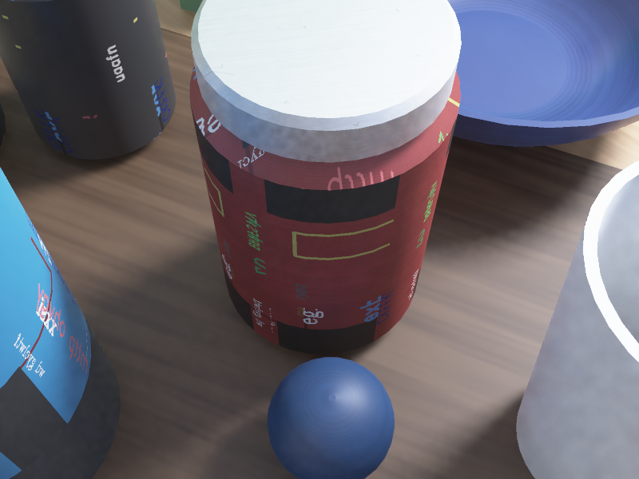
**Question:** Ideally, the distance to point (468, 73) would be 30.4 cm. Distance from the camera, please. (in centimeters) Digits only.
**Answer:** 33.5

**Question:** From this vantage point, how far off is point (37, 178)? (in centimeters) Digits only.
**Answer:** 30.4

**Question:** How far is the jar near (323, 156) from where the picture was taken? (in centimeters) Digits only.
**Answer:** 16.9

